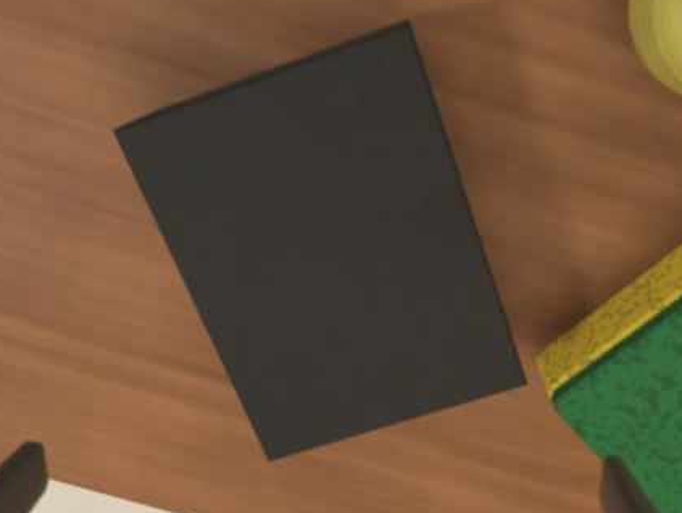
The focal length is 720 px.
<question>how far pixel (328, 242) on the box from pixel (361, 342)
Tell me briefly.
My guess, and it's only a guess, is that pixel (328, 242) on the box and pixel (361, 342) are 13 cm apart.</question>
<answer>roughly 2.7 cm</answer>
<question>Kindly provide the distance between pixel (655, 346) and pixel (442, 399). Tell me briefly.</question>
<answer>That's roughly 5.4 cm.</answer>
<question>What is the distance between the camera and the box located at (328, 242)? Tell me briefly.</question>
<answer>Somewhere near 16.6 cm.</answer>
